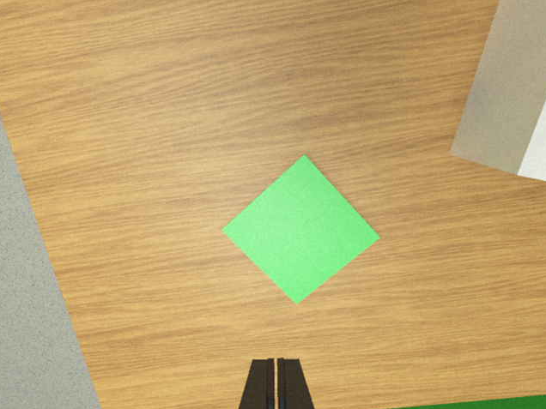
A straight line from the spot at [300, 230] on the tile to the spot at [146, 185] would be 11.8 cm long.
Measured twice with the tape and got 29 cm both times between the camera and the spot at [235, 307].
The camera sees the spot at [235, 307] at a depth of 29 cm.
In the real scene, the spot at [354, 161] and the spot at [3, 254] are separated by 149.3 cm, point to point.
